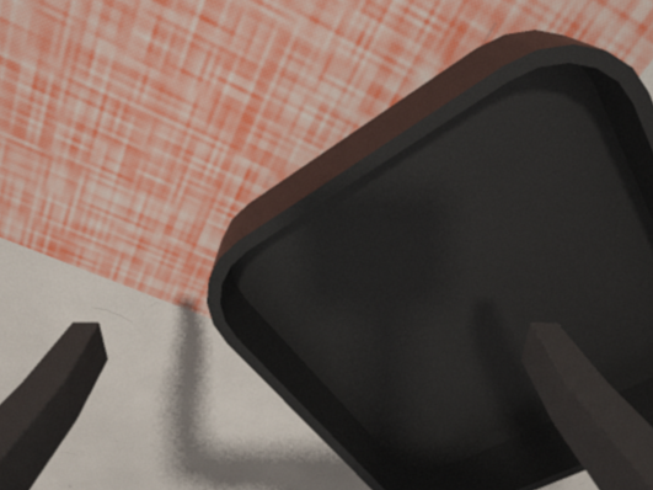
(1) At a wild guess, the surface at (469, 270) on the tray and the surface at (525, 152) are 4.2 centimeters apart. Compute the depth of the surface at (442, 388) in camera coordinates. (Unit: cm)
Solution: 19.6
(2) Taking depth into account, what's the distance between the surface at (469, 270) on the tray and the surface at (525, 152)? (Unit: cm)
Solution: 4
